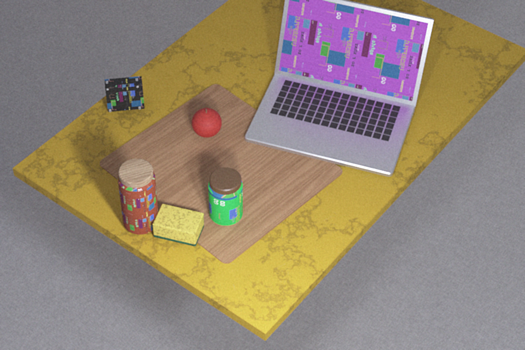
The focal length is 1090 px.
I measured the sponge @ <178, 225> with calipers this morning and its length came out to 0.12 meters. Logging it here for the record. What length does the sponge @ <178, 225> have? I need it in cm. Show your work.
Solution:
Physical size = 12.0 cm, as given
Answer: 12.0 cm
